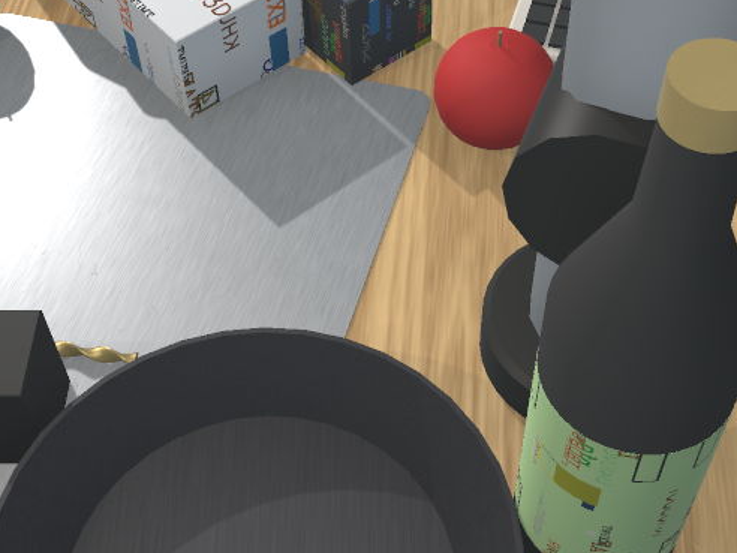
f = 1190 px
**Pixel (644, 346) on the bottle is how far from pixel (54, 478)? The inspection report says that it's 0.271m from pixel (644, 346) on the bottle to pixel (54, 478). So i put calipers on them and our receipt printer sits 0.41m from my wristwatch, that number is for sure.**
0.271m

